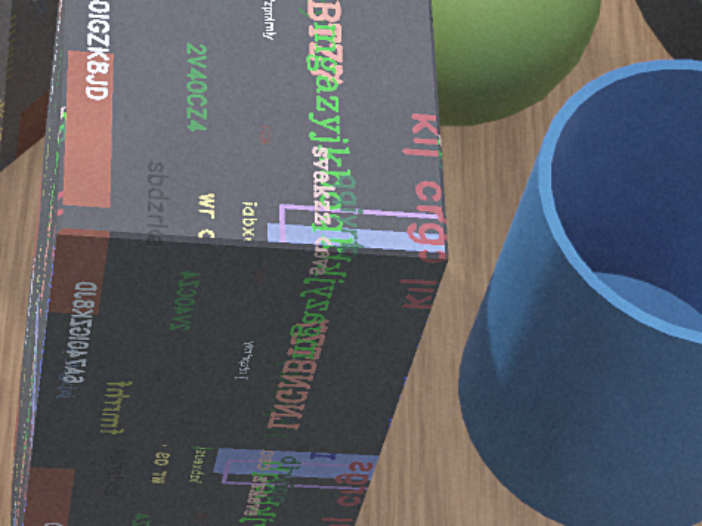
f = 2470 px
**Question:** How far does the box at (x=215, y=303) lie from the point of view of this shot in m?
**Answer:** 0.437

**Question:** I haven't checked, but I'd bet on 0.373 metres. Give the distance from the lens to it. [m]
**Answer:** 0.437

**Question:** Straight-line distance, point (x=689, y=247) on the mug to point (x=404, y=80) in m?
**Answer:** 0.229

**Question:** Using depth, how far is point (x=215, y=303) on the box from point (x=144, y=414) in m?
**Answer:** 0.041

